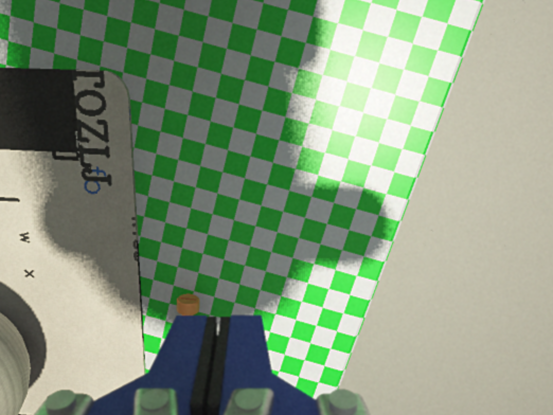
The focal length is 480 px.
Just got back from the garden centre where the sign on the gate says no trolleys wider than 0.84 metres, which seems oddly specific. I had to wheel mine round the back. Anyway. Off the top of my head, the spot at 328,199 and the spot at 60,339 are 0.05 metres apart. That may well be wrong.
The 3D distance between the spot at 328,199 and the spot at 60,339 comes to 0.13 metres.
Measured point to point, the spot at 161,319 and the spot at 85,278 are 0.04 metres apart.
